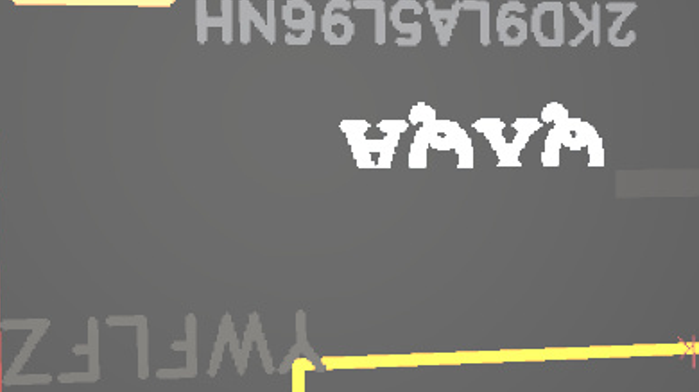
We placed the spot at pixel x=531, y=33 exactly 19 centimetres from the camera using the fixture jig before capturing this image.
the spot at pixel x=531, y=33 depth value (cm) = 19
